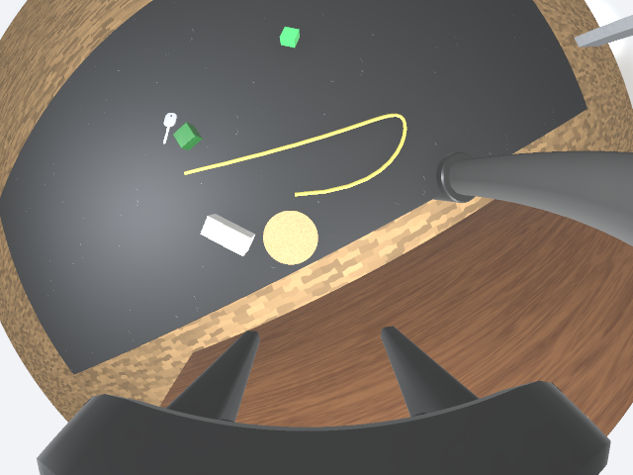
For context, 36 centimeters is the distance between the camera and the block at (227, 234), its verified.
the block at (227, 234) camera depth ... 36 centimeters
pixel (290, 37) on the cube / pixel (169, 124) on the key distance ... 25.2 centimeters
